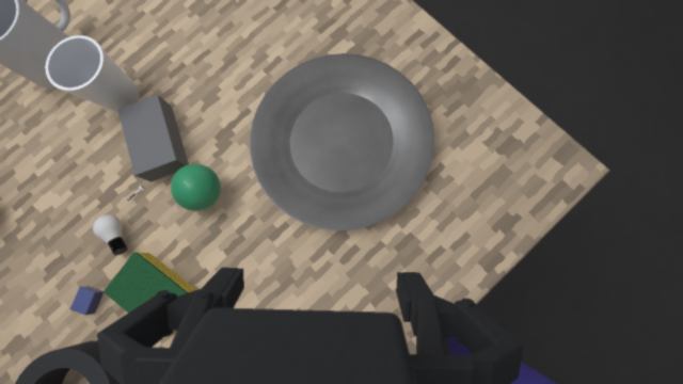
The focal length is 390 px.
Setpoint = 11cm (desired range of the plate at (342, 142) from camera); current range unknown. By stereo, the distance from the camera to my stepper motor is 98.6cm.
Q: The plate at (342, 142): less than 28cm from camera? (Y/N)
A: N.
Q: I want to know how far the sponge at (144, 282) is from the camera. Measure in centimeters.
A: About 43.9cm.
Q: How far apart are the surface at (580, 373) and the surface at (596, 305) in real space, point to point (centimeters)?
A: About 19.5cm.
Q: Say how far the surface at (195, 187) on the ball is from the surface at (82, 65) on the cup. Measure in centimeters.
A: About 22.3cm.
